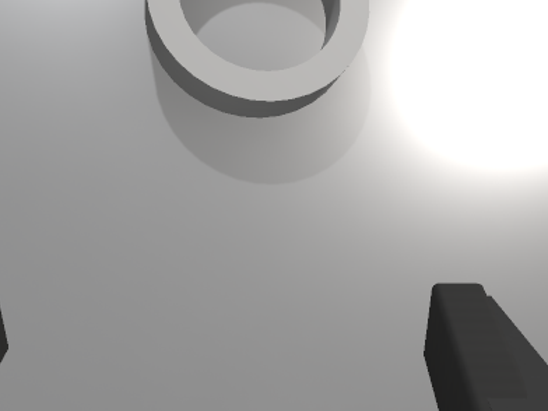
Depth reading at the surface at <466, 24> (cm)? 35.6 centimeters.
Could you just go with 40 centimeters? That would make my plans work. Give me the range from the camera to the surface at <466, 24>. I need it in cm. 35.6 centimeters.
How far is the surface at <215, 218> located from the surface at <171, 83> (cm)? 6.7 centimeters.
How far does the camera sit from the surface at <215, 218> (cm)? 30.8 centimeters.
